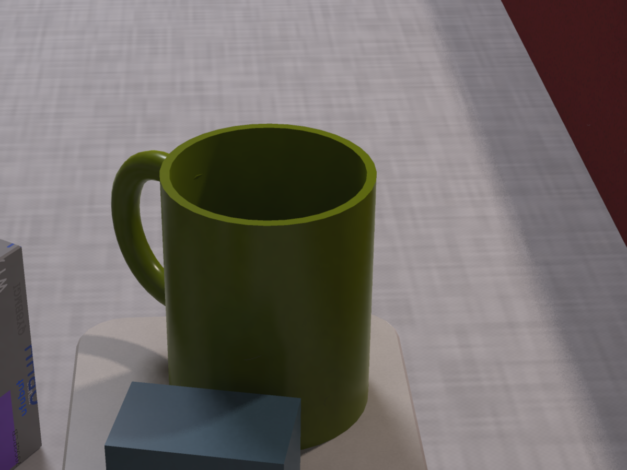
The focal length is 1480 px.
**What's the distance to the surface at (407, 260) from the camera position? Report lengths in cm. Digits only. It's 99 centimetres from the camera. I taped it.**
99

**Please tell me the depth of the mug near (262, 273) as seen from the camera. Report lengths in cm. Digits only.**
58.4

